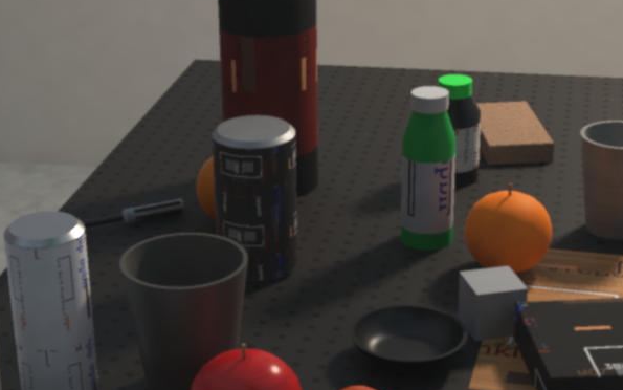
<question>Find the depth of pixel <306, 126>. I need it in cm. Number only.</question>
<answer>124.1</answer>
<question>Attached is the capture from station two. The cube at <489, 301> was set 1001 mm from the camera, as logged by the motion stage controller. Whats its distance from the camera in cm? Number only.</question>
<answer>100.1</answer>
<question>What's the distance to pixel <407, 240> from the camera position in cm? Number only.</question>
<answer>116</answer>
